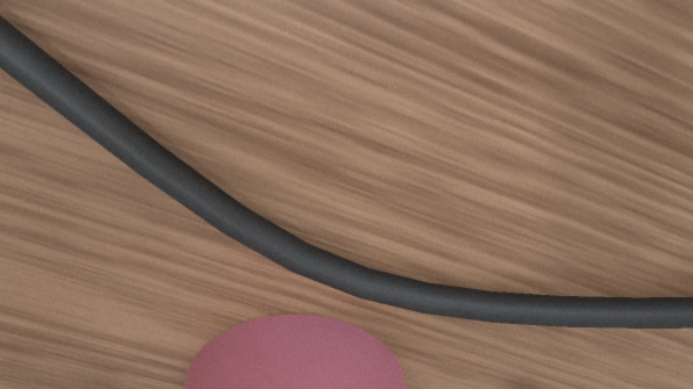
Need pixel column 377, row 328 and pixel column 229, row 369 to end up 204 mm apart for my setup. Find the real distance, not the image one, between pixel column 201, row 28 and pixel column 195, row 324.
Around 55 mm

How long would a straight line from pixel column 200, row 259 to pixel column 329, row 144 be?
Around 30 mm

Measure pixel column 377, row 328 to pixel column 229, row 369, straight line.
Around 27 mm

